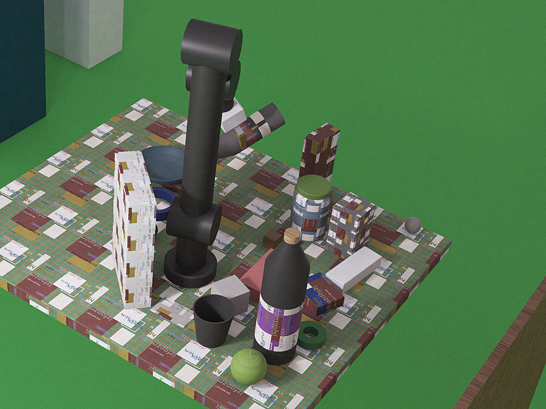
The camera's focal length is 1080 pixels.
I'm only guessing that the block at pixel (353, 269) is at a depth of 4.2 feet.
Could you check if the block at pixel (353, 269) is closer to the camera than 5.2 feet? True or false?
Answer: False.
